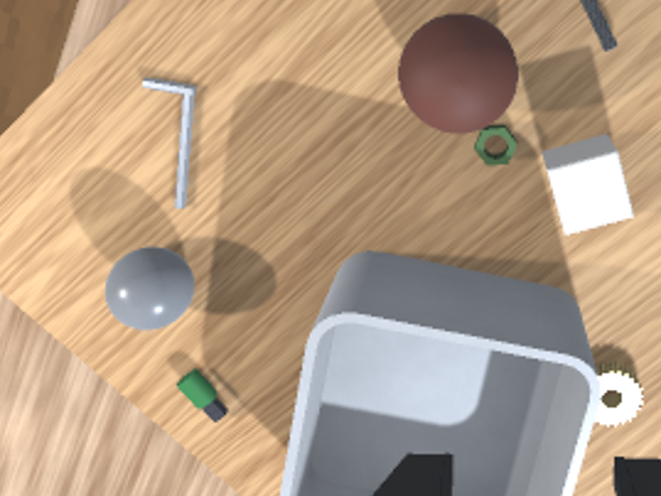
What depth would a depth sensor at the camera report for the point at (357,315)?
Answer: ~35.5 cm
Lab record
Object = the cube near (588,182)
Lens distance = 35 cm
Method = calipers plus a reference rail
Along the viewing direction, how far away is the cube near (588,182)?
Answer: 35 cm
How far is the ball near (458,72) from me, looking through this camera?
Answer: ~32.1 cm
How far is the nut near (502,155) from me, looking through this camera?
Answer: ~38.1 cm
